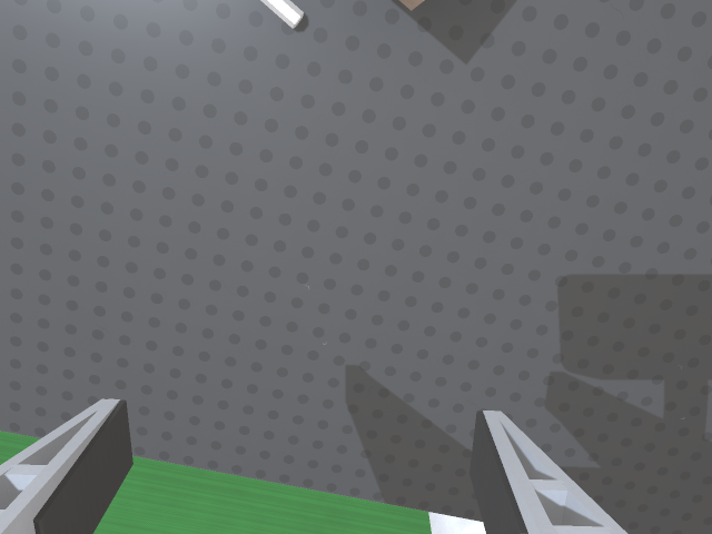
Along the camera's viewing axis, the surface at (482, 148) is 22 centimetres out.
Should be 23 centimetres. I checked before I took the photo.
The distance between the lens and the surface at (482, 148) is 23 centimetres.
